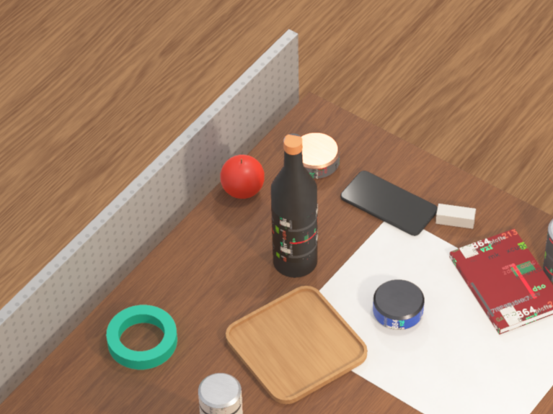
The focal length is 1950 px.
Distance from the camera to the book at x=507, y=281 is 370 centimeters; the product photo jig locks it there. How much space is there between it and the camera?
Using the given value, 370 centimeters.
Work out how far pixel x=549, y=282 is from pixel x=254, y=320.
Straight line: 56 centimeters.
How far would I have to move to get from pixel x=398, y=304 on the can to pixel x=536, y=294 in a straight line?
I get 27 centimeters.
